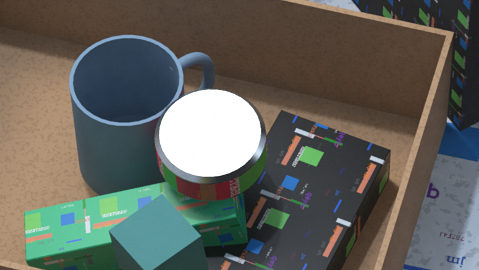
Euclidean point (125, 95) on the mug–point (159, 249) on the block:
0.2 meters
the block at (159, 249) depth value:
1.8 meters
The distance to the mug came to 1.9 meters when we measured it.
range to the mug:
1.9 meters
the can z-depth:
1.8 meters
